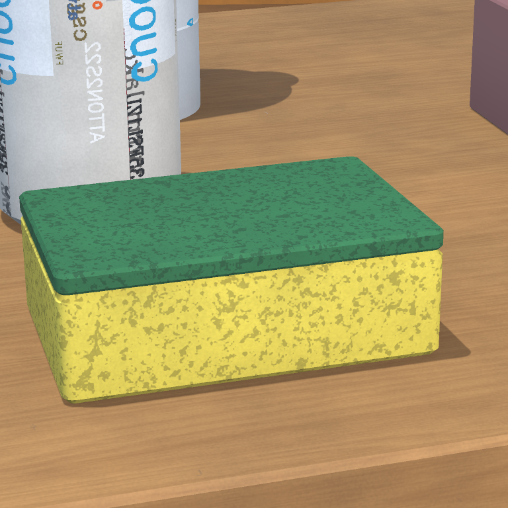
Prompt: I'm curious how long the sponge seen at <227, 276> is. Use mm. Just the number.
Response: 124

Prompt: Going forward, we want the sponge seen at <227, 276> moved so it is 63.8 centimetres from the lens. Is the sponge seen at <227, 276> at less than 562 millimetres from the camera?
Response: yes

